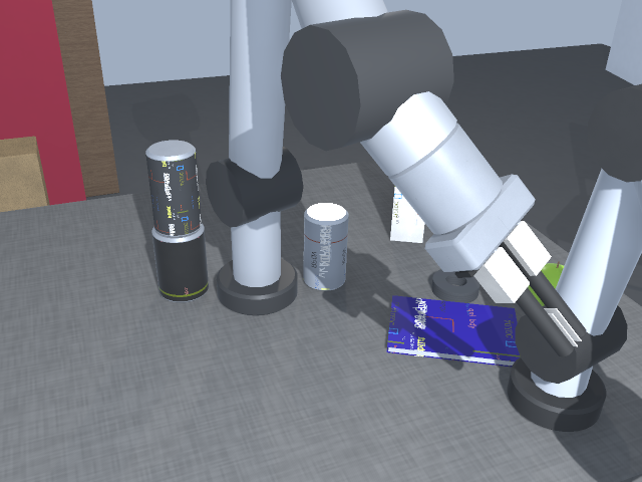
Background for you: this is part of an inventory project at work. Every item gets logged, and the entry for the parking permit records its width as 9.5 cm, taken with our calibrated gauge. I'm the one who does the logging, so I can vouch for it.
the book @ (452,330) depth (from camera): 91.6 cm
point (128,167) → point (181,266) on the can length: 289.6 cm
